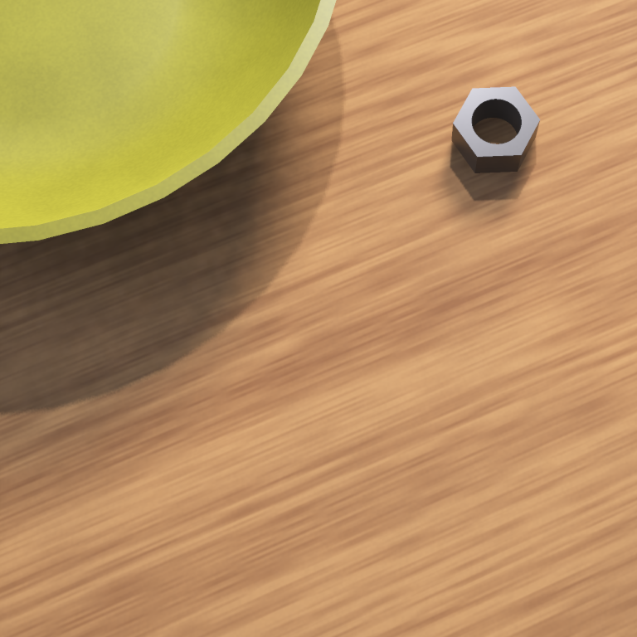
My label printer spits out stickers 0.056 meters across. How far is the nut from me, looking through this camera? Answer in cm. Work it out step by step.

Real size ≈ 1.8 cm
Edge pixels: (452, 130), (537, 130)
Size in the image = 537 − 452 = 85 px
Focal length ≈ 1080 px
Distance from the camera = focal length × real size / size in the image = 1080 × 1.8 / 85 = 22.9 cm
